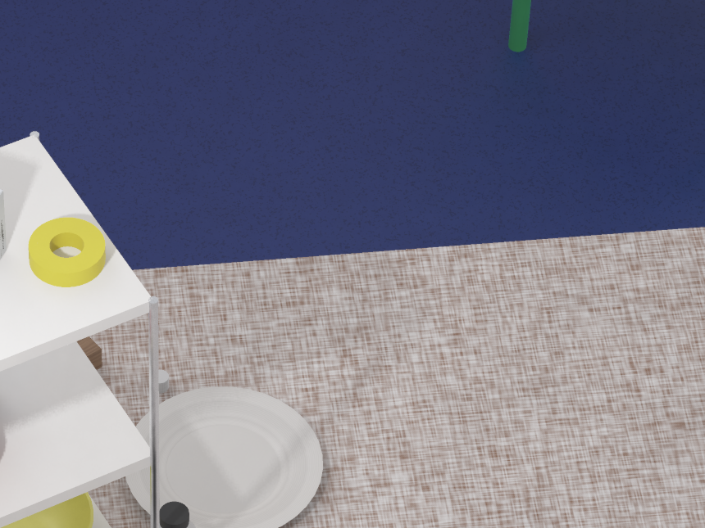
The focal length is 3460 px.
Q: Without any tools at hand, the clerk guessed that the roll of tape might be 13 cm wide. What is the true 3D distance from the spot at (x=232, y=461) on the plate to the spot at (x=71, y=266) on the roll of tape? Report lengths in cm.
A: Roughly 52 cm
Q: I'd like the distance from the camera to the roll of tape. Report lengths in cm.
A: Roughly 317 cm
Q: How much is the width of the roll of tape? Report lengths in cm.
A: Roughly 7 cm
